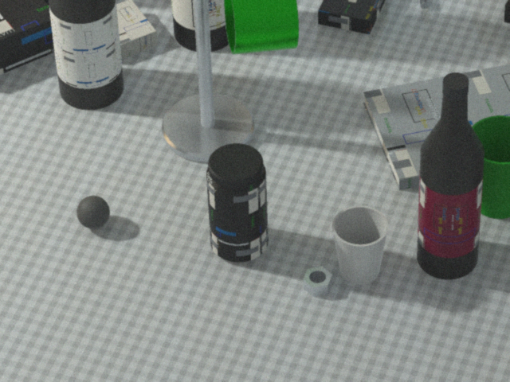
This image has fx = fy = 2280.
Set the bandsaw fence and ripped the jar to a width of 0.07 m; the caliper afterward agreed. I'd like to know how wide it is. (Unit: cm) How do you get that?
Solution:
Real size ≈ 7.0 cm, as given
There's nothing to calculate: the width is 7.0 cm.
